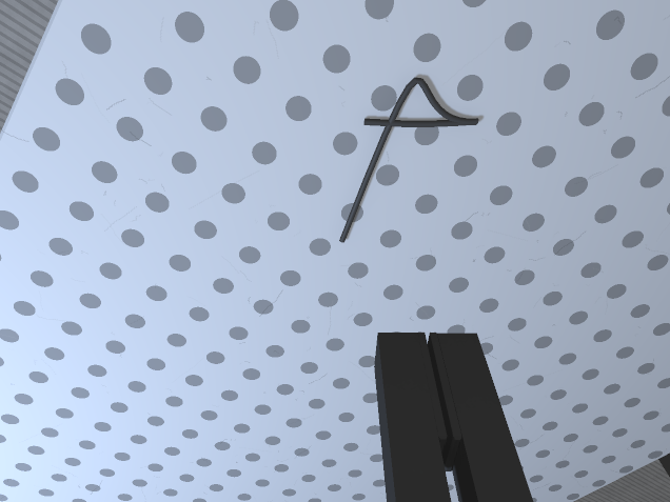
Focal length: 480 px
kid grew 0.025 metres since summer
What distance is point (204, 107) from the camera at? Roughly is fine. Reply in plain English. Estimated at 0.27 metres.
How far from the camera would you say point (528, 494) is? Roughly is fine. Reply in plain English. It's 0.08 metres away.
